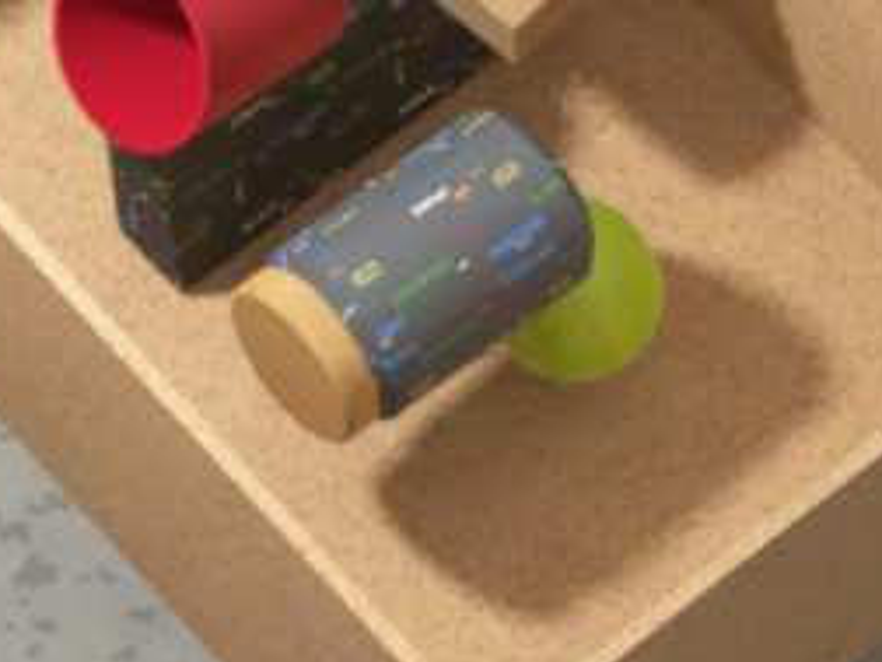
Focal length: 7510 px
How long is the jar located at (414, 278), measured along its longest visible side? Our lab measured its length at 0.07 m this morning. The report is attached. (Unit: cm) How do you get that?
Physical size = 7.0 cm (as stated)
So the length is 7.0 cm.
